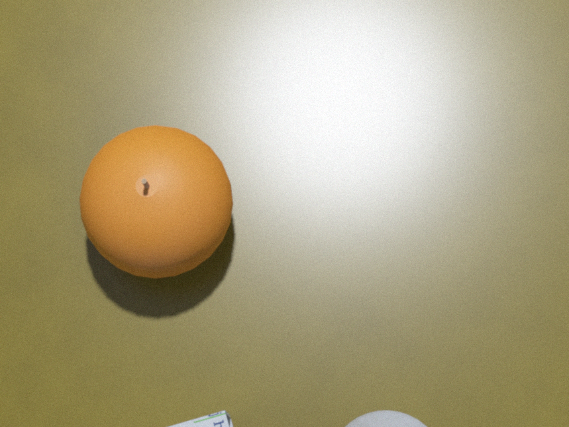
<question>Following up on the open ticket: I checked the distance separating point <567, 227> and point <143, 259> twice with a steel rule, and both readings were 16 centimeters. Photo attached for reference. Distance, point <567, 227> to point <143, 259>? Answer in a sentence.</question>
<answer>The direct distance between point <567, 227> and point <143, 259> works out to 16 centimeters.</answer>
